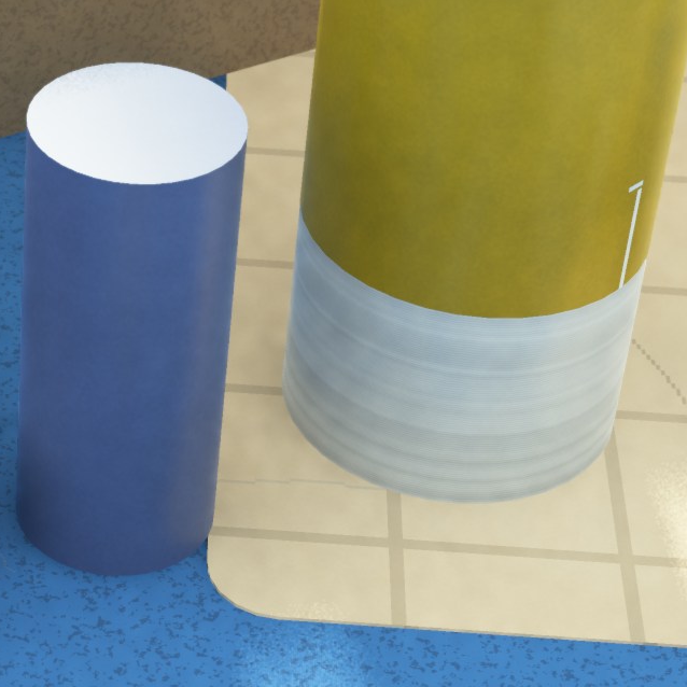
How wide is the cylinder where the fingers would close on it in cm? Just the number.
3.3
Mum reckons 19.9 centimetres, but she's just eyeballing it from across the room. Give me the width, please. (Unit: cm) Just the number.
3.3
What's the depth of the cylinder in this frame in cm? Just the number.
40.8
